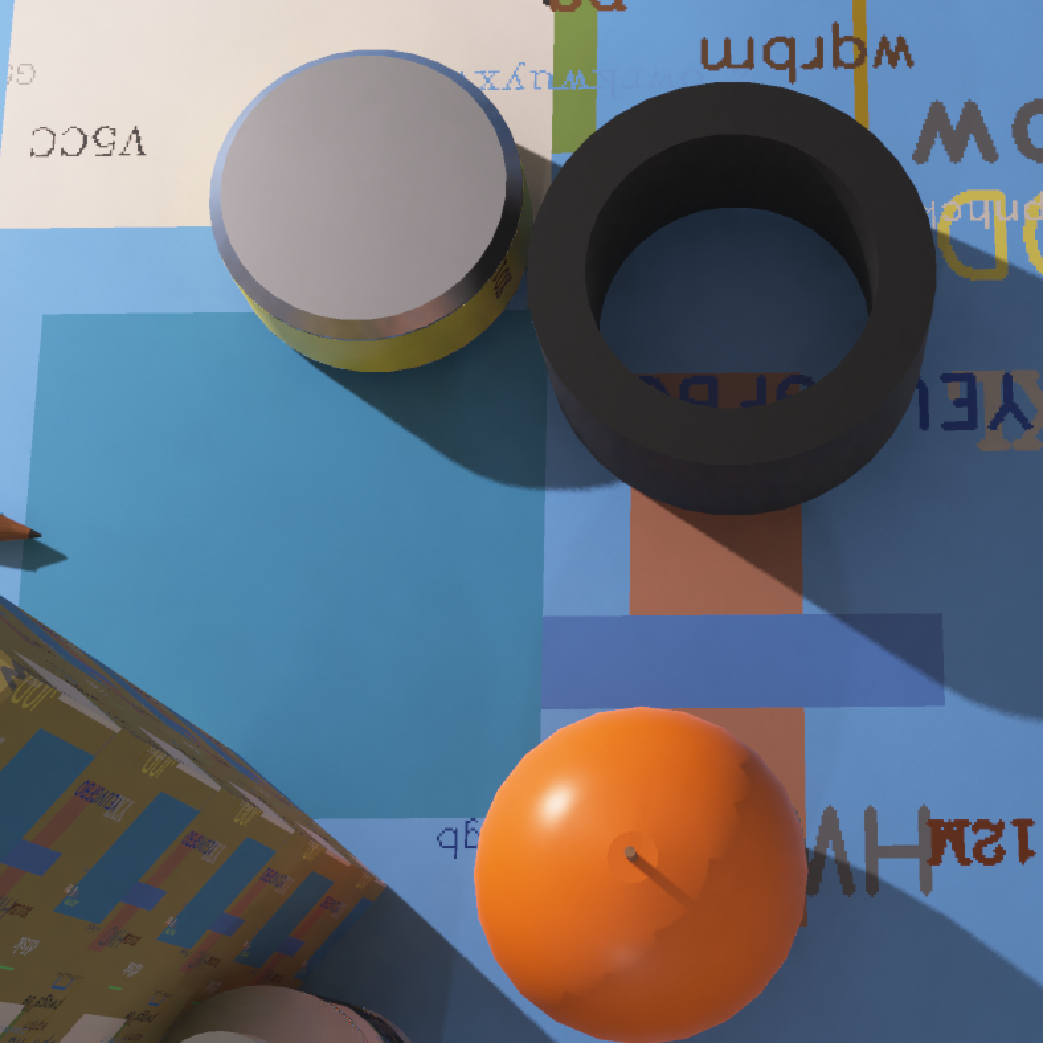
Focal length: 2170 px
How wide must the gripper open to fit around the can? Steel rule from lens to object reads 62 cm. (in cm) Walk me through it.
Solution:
Distance: about 62.0 cm (from the question)
Edges: (224, 260), (521, 162)
Apparent size = sqrt((521 - 224)^2 + (260 - 162)^2) = 313 px
Real size = distance * apparent size / focal length = 62.0 * 313 / 2170 = 8.9 cm
